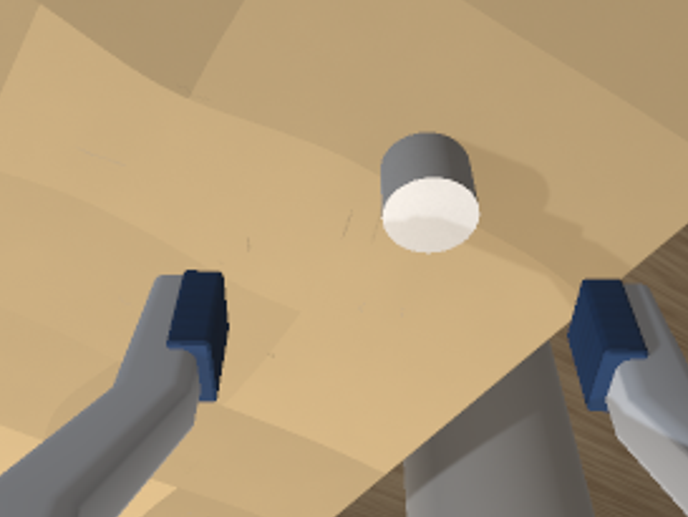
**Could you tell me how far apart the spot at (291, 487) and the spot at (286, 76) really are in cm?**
Straight-line distance, the spot at (291, 487) to the spot at (286, 76): 15.9 cm.

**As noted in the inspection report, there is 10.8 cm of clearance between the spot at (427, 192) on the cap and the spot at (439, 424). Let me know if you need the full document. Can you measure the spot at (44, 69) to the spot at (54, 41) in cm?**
The segment joining the spot at (44, 69) and the spot at (54, 41) has a length of 0.8 cm.

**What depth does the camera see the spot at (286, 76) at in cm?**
The camera is separated from the spot at (286, 76) by 17.6 cm.

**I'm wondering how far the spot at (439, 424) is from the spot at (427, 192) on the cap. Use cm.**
A string stretched from the spot at (427, 192) on the cap to the spot at (439, 424) would measure 10.8 cm.

